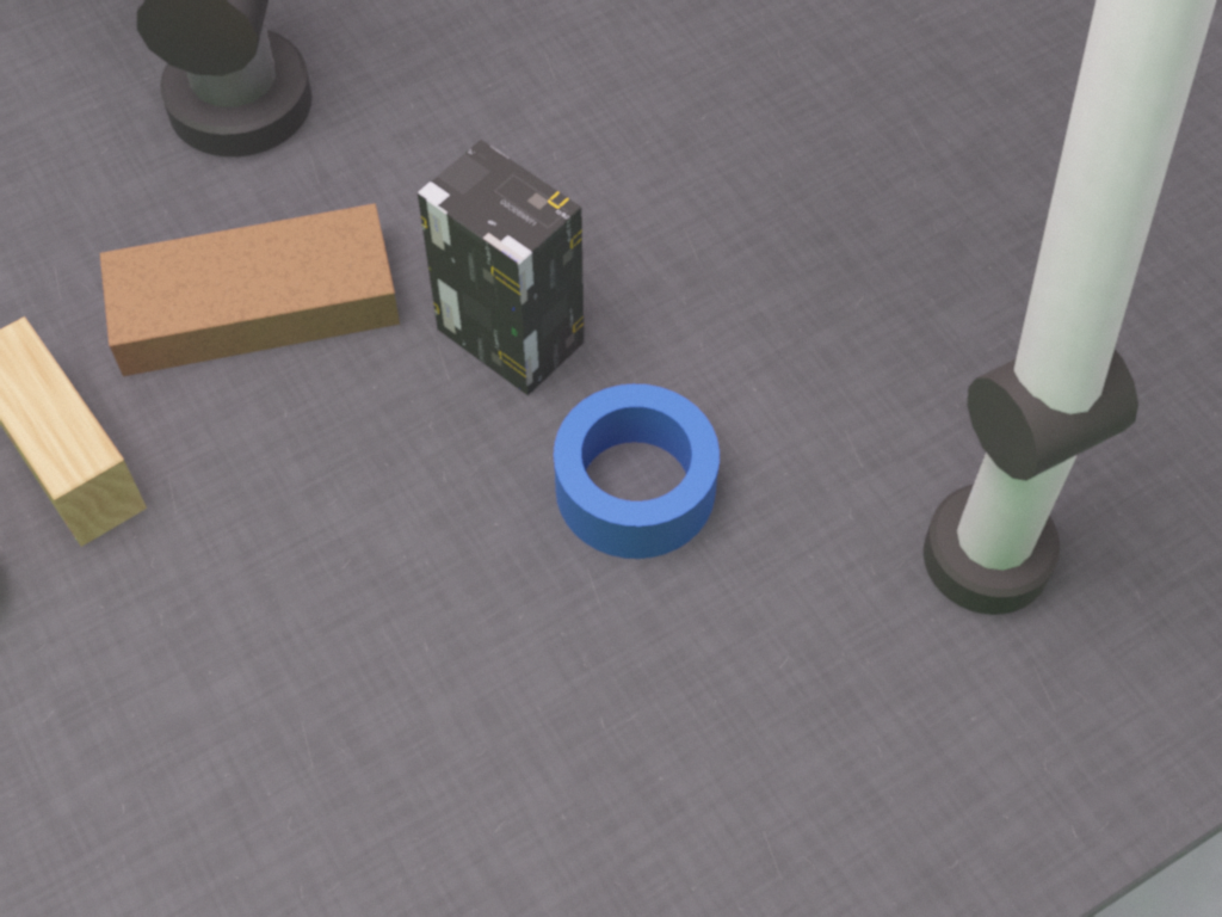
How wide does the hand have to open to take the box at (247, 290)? 3.7 inches
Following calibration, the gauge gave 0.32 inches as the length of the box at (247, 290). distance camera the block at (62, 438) 44.2 inches
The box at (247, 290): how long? Roughly 8.1 inches. The 0.32 inches figure must have the wrong number or unit.
